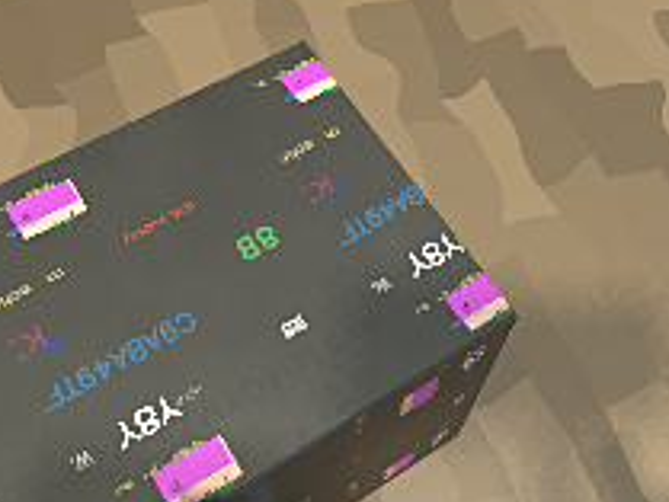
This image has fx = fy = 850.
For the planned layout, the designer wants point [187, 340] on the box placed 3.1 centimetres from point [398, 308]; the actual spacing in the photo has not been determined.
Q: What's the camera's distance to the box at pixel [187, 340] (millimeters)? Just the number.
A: 175
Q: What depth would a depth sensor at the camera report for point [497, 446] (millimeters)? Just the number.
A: 265
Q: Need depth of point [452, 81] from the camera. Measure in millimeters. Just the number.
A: 329
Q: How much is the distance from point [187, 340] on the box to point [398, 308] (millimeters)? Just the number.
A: 44
